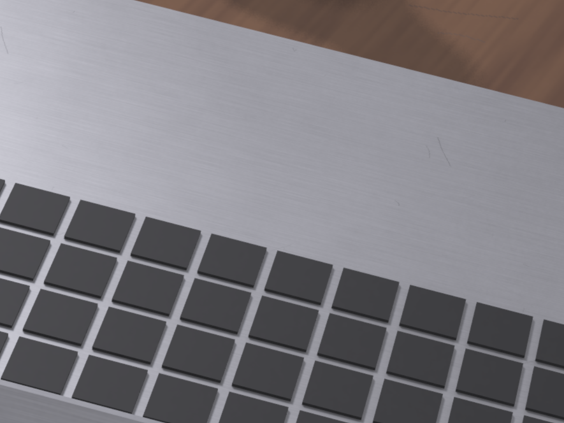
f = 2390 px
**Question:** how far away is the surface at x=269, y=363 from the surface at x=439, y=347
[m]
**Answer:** 0.048 m.

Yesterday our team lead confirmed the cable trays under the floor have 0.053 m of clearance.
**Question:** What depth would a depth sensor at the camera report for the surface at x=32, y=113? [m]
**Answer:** 0.693 m.

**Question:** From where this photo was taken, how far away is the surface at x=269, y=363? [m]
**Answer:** 0.63 m.

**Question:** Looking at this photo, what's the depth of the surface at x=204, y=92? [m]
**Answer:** 0.711 m.

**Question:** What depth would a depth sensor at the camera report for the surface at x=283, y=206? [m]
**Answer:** 0.678 m.

